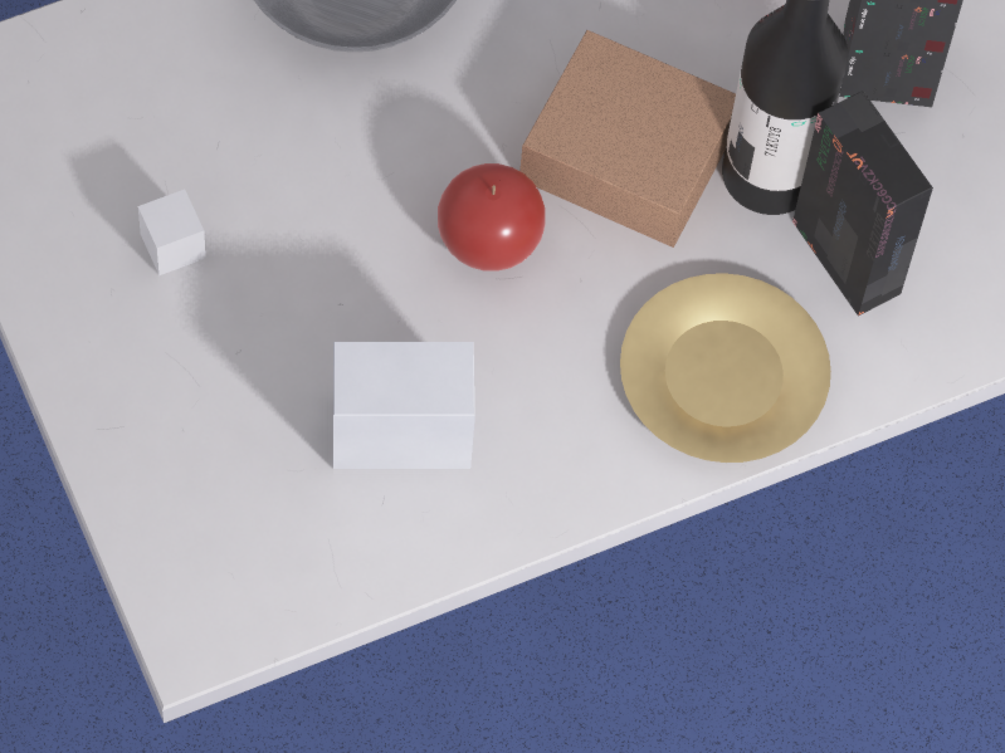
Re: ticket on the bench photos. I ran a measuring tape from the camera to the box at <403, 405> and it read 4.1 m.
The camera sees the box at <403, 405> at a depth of 4.1 m.
